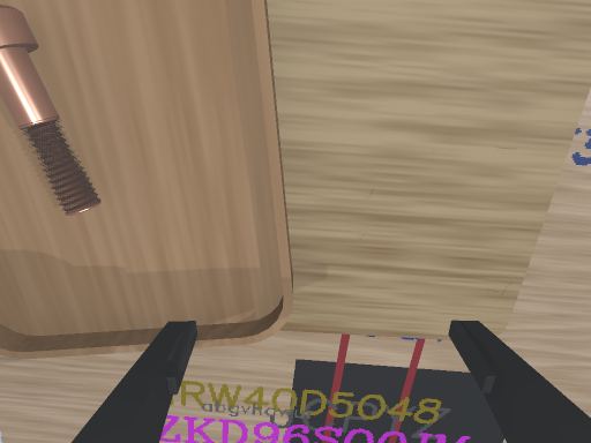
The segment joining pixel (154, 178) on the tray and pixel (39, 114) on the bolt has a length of 37mm.
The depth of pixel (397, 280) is 148mm.
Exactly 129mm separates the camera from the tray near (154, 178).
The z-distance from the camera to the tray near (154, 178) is 129mm.
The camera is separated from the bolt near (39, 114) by 108mm.
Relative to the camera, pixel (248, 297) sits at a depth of 148mm.
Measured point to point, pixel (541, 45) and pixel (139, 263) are 157mm apart.
